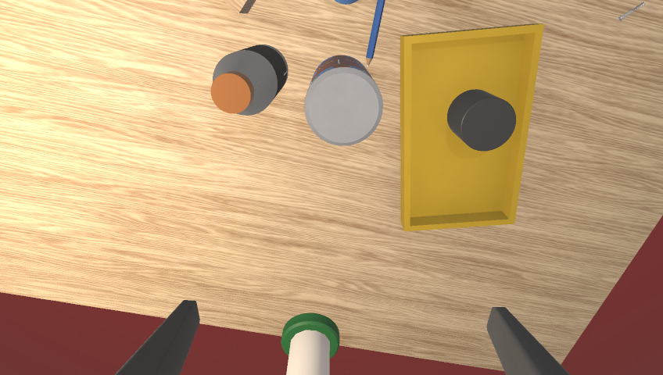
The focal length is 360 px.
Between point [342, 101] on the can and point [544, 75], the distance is 25.9 centimetres.
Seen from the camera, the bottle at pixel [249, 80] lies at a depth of 27.7 centimetres.
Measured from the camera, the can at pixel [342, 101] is 29.6 centimetres away.
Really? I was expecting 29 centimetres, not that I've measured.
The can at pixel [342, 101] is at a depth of 29.6 centimetres.
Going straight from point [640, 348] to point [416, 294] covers 183.2 centimetres.
